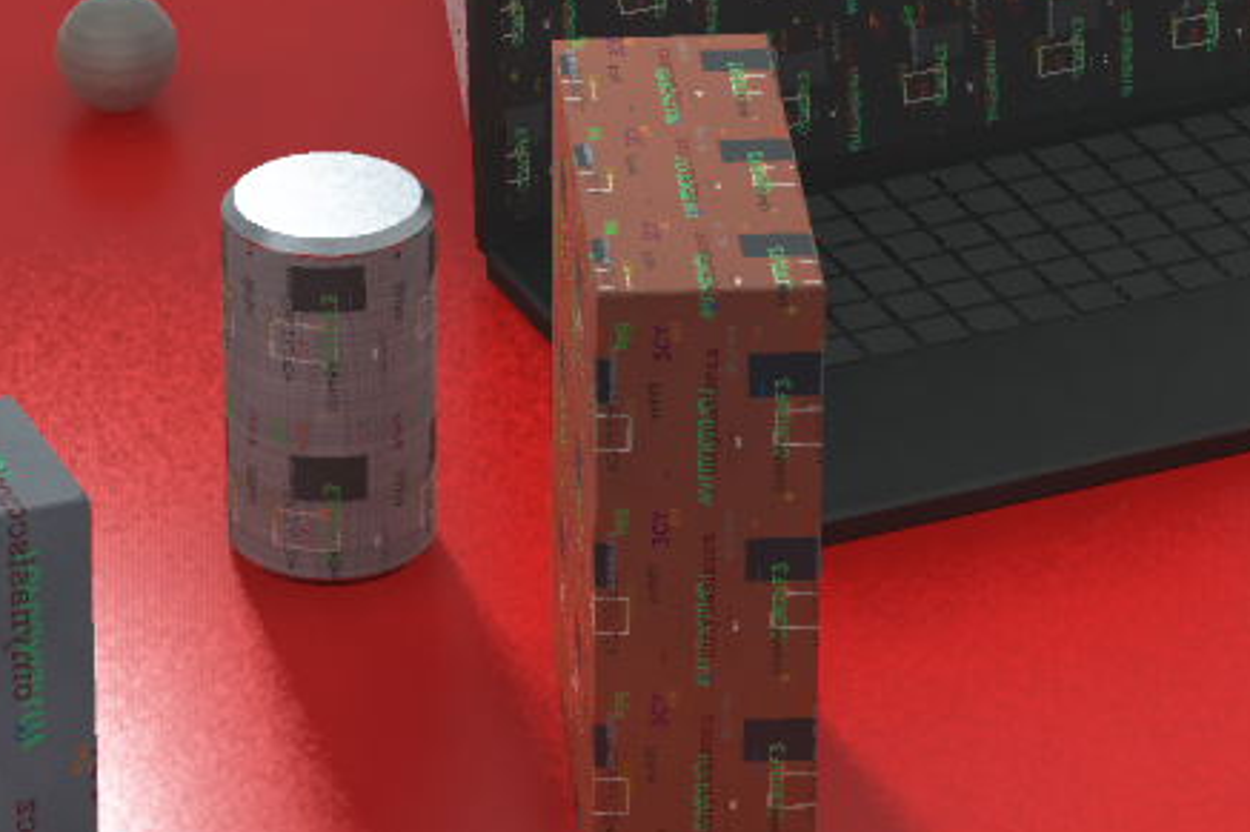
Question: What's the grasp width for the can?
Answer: Approx. 0.06 m

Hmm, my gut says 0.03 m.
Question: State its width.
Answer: Approx. 0.06 m

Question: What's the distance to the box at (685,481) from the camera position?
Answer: Approx. 2.24 m

